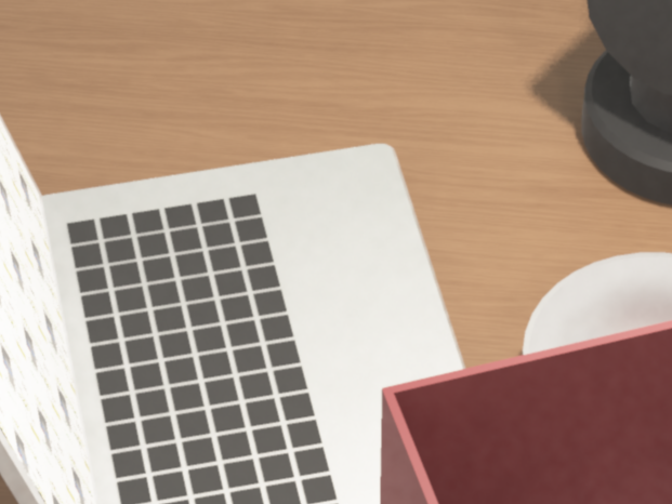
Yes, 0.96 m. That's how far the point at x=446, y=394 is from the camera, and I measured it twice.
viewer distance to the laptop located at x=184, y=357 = 1.2 m.
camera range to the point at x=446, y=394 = 0.96 m.
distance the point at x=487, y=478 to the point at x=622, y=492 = 0.07 m.
